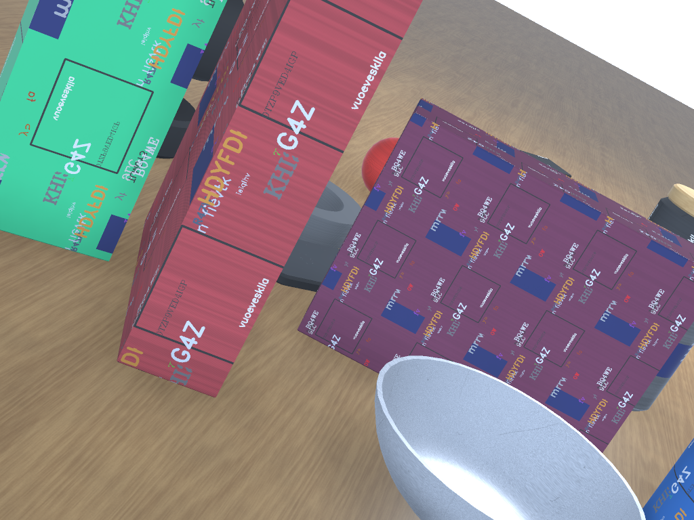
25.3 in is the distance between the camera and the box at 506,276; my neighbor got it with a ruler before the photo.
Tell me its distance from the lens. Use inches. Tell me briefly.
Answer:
Depth: 25.3 in.
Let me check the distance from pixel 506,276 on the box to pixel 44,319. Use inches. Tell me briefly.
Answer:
Straight line: 11 in.
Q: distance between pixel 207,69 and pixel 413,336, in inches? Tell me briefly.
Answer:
12 in
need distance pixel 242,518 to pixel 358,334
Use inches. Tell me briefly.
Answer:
8.5 in
